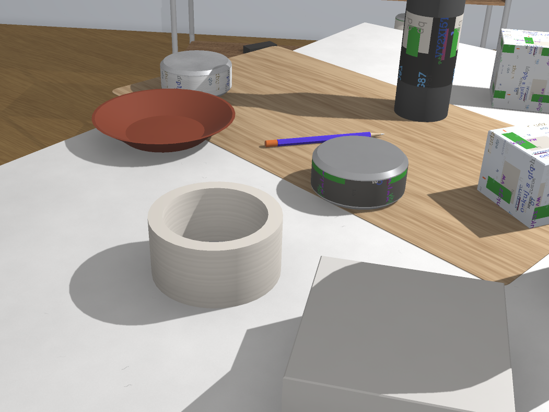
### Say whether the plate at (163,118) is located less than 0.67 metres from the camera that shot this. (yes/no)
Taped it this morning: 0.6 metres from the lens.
Yes

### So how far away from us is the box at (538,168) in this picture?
0.448 metres.

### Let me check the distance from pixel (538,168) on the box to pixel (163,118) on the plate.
Straight line: 0.306 metres.

